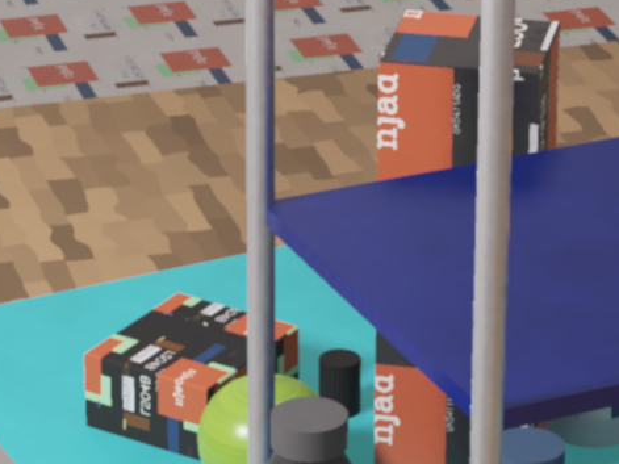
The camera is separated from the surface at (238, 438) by 152cm.
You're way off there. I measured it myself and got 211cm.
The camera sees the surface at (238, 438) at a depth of 211cm.
